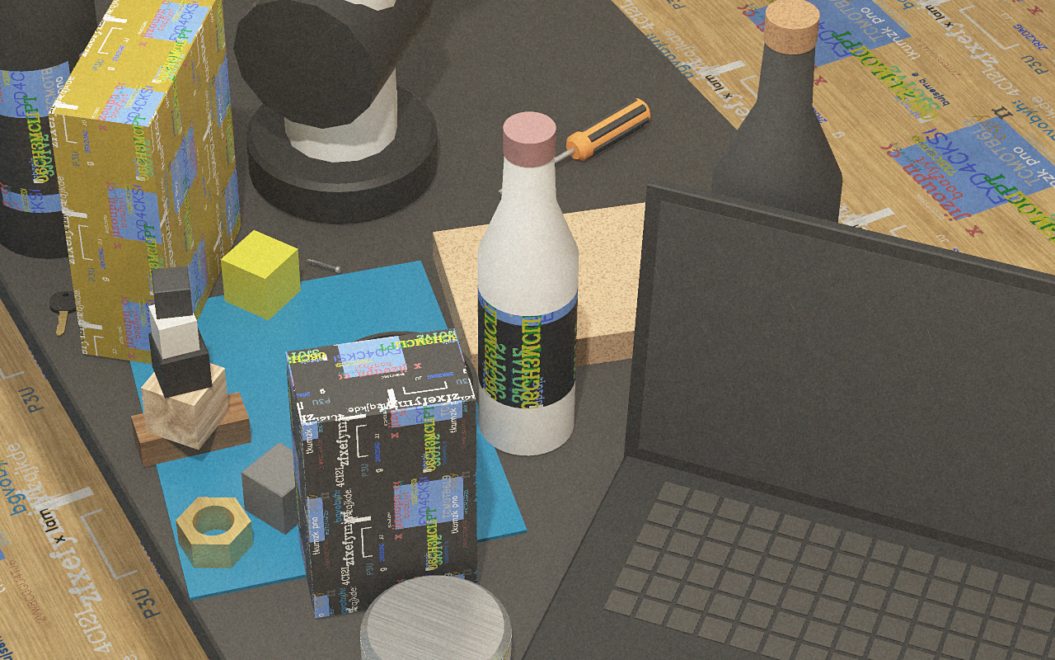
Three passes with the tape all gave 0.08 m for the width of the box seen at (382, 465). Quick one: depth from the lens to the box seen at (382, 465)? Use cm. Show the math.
Real size ≈ 8.0 cm, as given
Edges: (295, 479), (476, 466)
Apparent size = √((476 − 295)² + (479 − 466)²) = 181 px
Focal length ≈ 2580 px
Depth = focal length × real size ÷ apparent size = 2580 × 8.0 ÷ 181 = 114.0 cm
